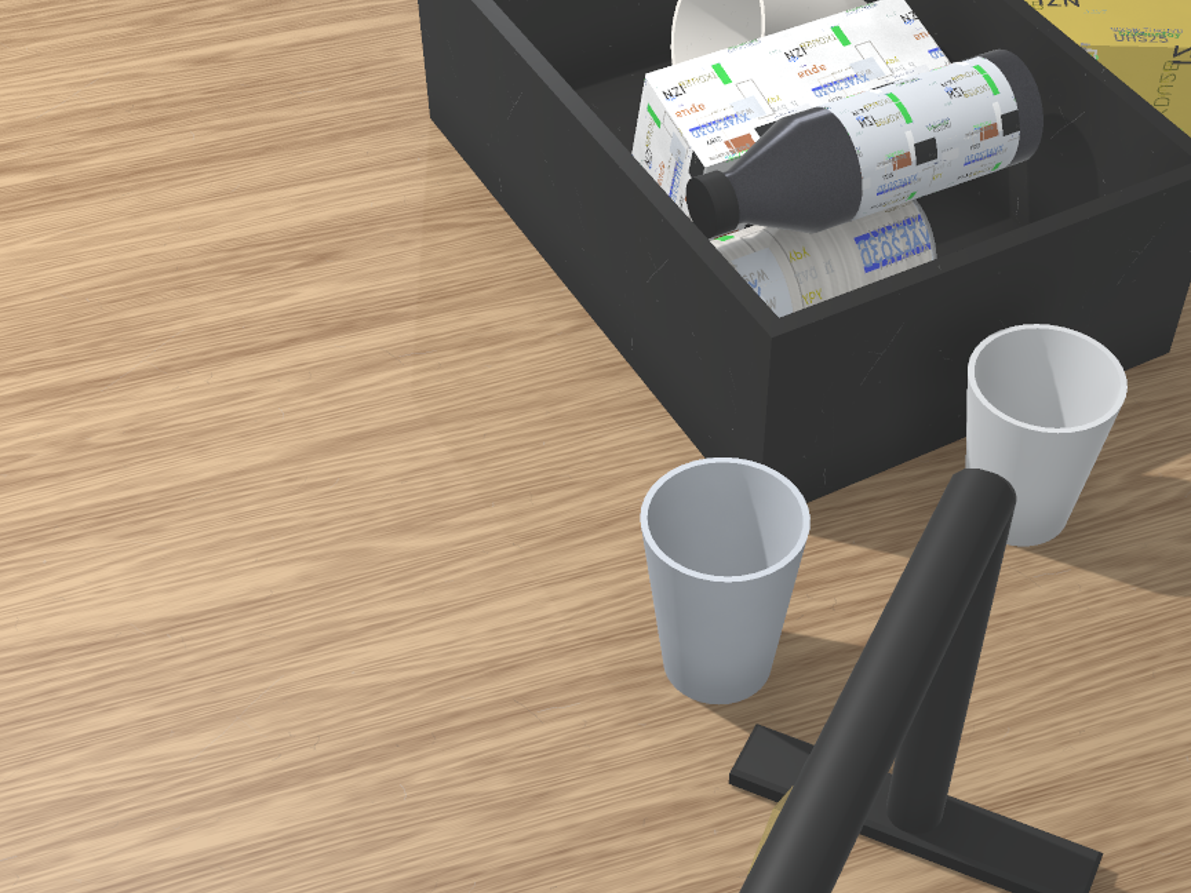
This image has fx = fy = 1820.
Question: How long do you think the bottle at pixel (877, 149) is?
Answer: 19.2 centimeters or so.

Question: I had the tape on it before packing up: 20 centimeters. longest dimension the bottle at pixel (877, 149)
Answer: The answer is 20 centimeters.

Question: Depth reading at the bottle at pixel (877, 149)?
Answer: 93.1 centimeters.

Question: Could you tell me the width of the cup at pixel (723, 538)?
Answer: 6.7 centimeters wide.

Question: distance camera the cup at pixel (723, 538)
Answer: 85.4 centimeters from the camera.

